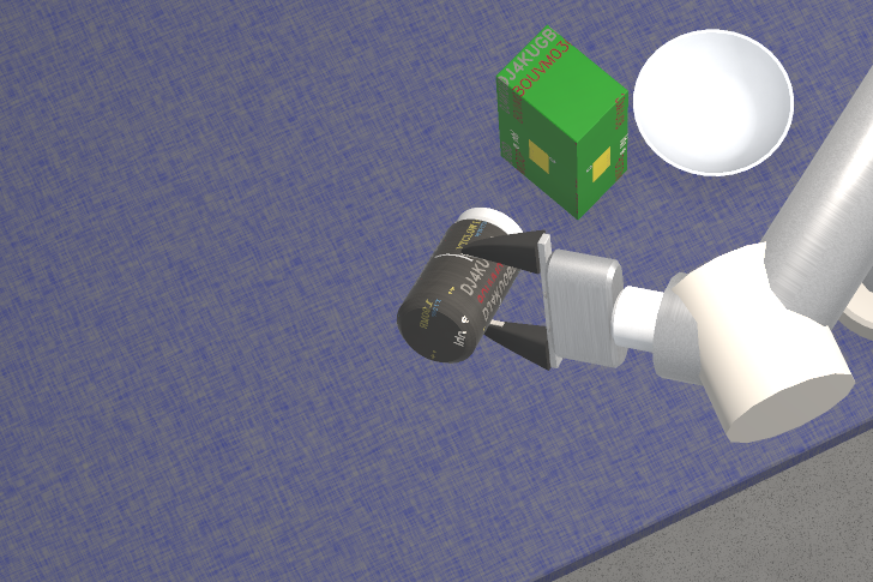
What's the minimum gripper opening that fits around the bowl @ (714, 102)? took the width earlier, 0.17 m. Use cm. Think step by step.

Actual size = 17.0 cm (given)
No estimate is needed, so the answer is 17.0 cm.
